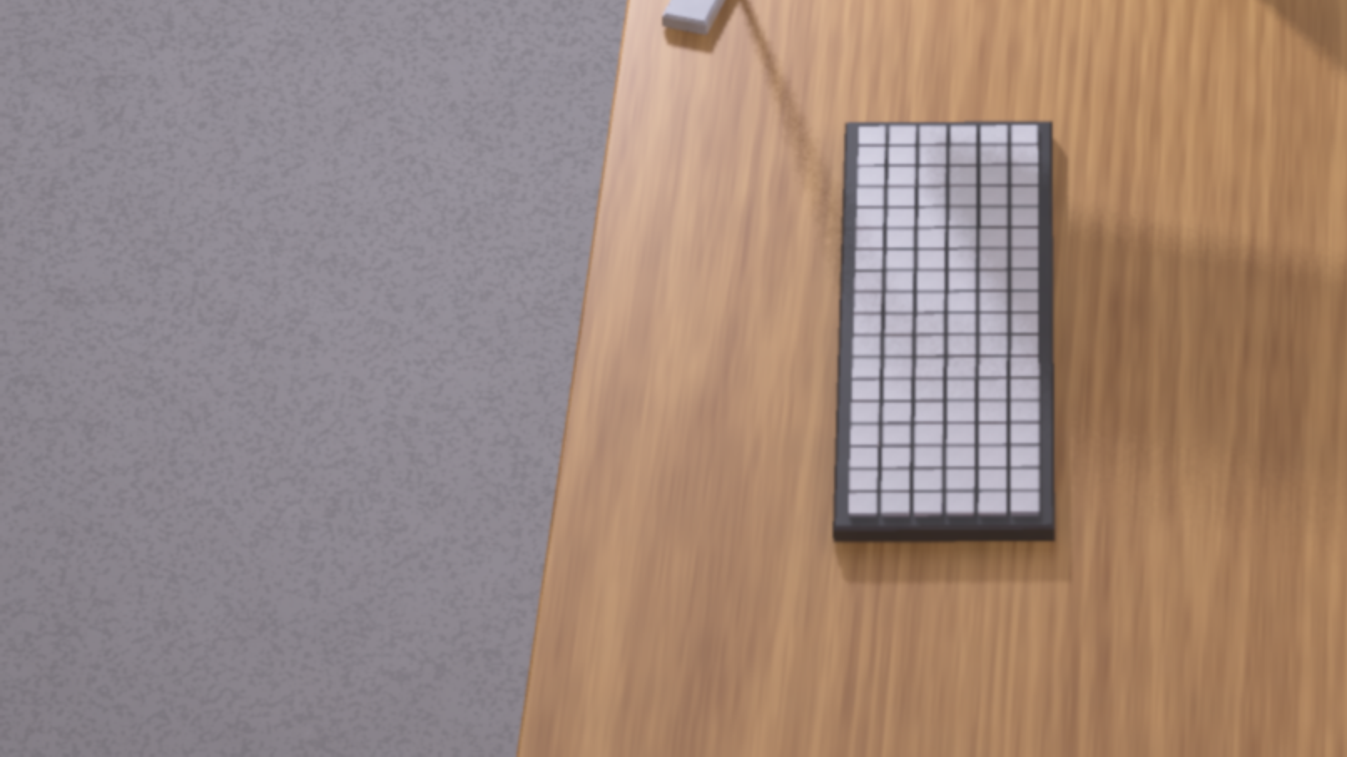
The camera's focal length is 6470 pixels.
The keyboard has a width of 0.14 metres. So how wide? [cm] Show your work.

Actual span = 14.0 cm (your figure)
There's nothing to calculate: the width is 14.0 cm.
